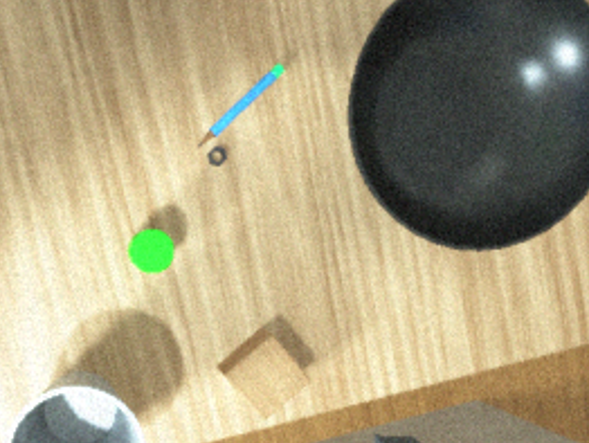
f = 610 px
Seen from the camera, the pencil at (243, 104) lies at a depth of 18.5 in.
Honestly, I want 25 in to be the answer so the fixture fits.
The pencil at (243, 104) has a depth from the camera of 18.5 in.
